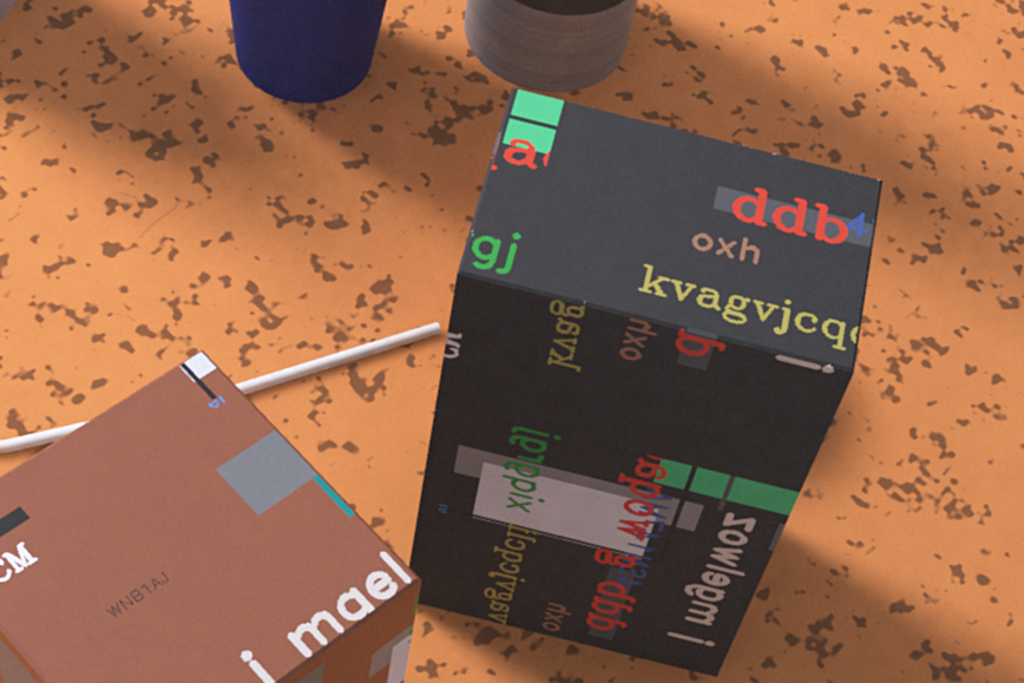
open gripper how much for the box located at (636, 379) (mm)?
97 millimetres.
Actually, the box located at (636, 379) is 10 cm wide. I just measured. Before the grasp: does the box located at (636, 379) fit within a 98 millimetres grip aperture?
No.
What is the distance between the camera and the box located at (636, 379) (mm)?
544 millimetres.
